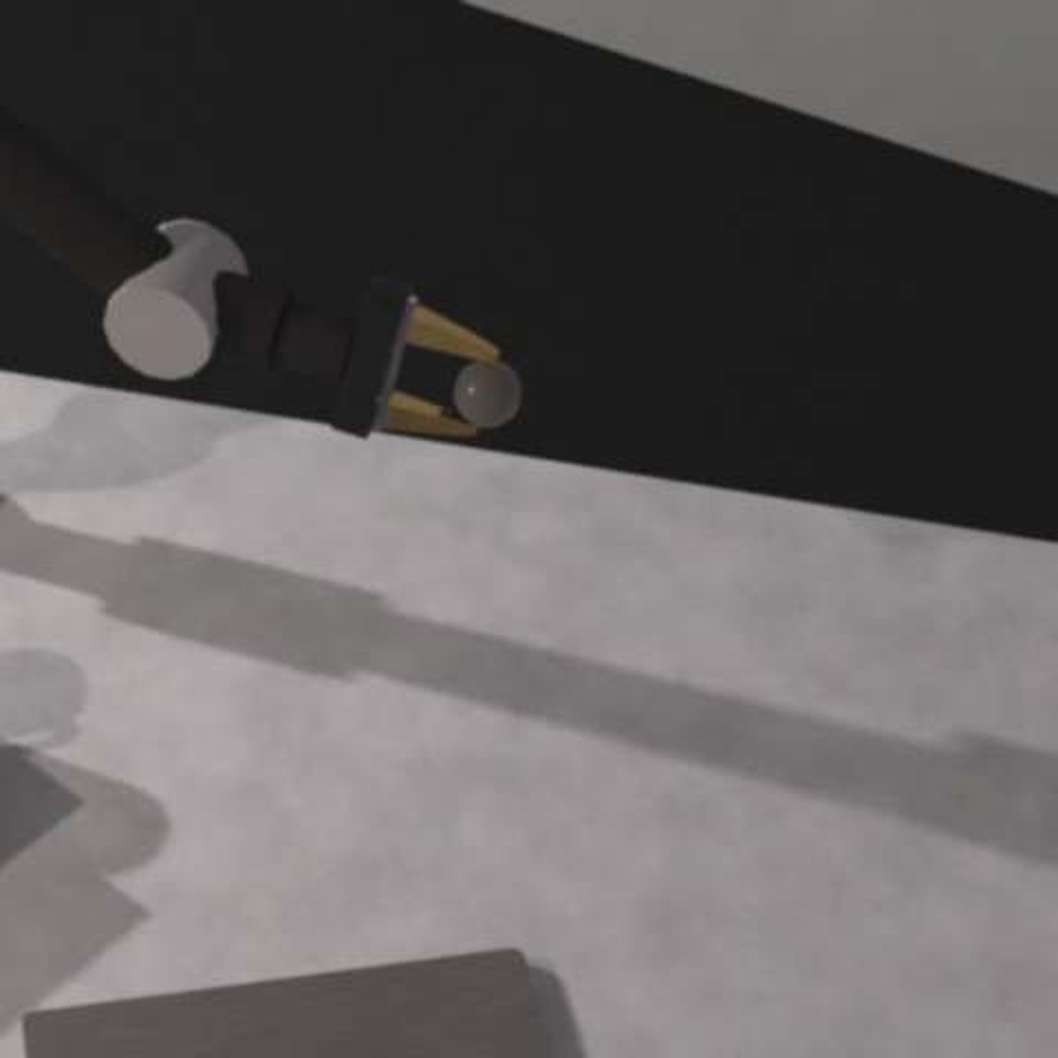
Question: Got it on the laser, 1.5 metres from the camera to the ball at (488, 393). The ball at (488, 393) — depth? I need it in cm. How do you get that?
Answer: Distance from the camera = 150.0 cm, as given
So the depth is 150.0 cm.
